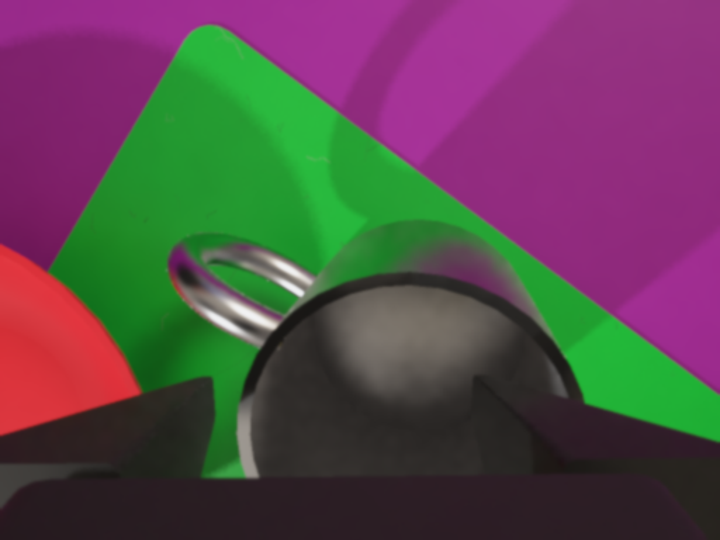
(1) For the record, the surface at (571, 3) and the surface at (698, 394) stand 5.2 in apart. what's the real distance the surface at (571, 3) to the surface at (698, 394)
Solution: 5.2 in.
